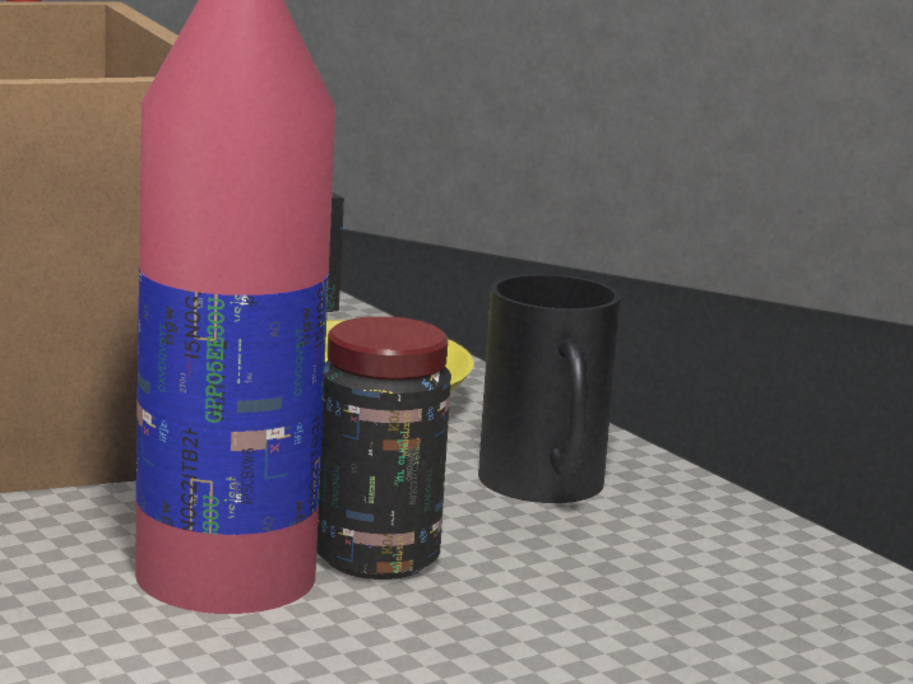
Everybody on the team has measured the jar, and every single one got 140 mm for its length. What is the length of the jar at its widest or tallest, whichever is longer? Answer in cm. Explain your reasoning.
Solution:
True size ≈ 14.0 cm (your figure)
Answer: 14.0 cm
